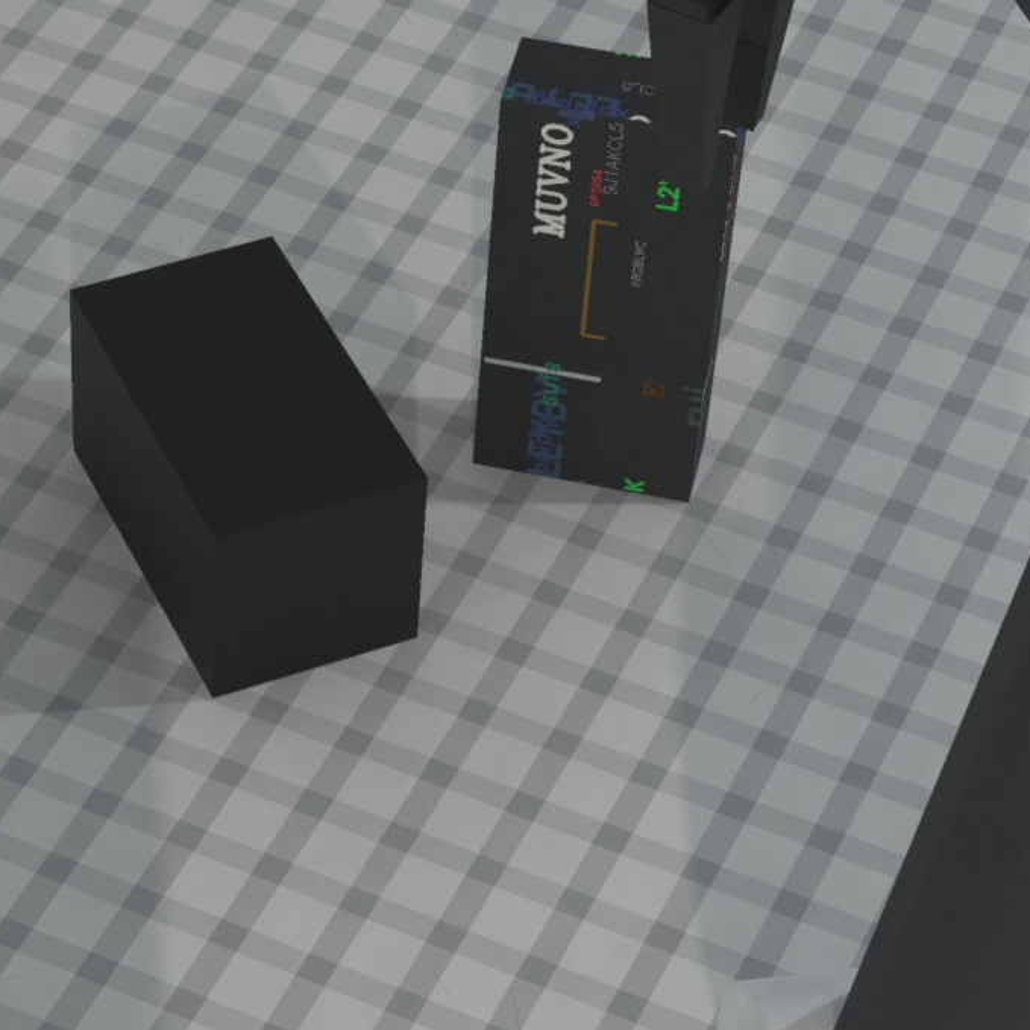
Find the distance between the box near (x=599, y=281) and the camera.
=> approximately 5 ft
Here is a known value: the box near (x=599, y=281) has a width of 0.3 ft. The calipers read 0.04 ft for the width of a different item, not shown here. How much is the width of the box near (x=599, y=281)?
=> 0.3 ft
